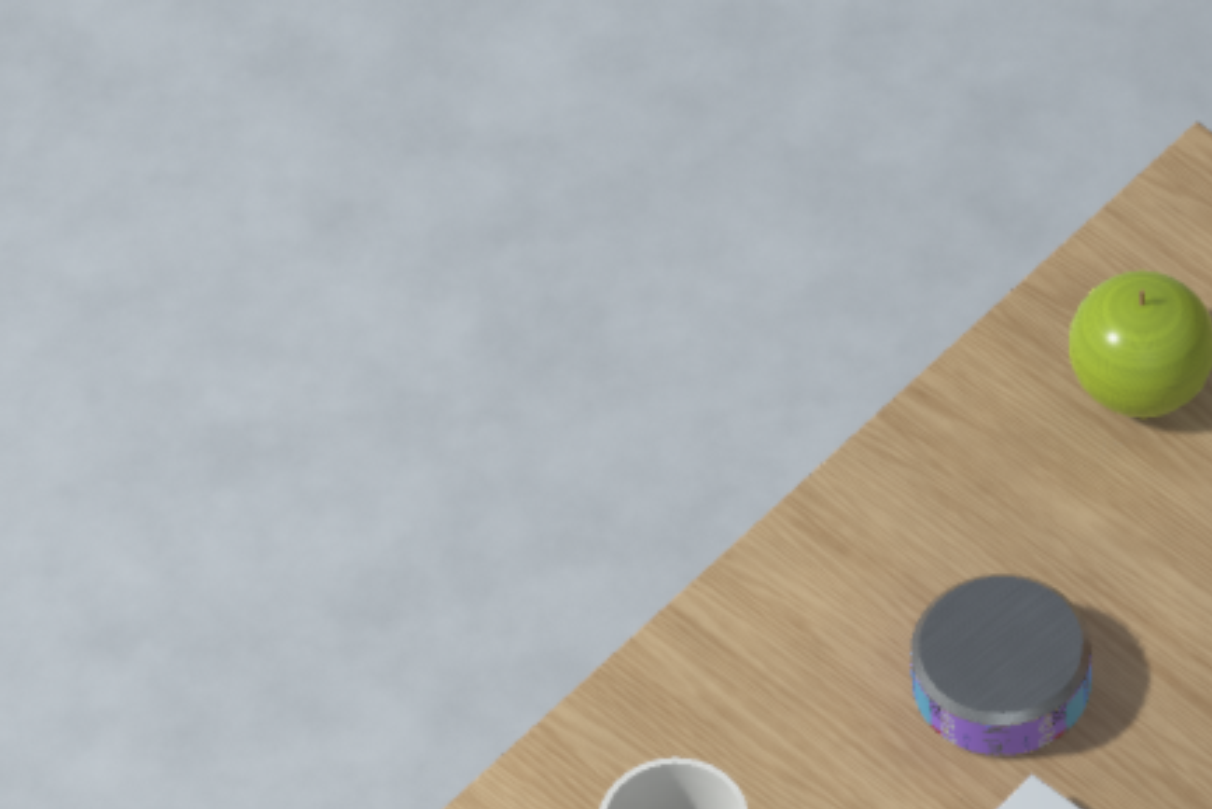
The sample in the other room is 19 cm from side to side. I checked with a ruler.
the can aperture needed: 8 cm
